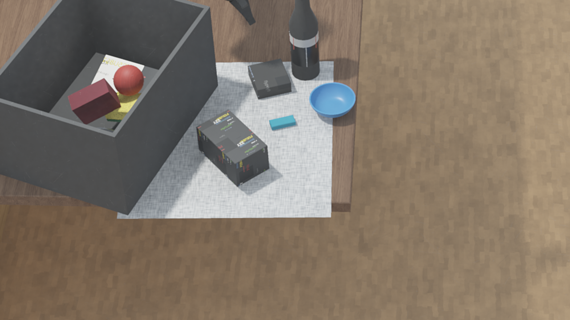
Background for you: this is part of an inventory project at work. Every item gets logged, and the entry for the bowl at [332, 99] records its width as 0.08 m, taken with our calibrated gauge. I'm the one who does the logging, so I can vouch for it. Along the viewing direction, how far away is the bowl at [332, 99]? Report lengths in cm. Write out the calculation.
True size ≈ 8.0 cm (your figure)
Edges: (309, 100), (355, 100)
Size in the image = 355 − 309 = 46 px
Focal length ≈ 1660 px
Depth = focal length × true size / size in the image = 1660 × 8.0 / 46 = 288.7 cm
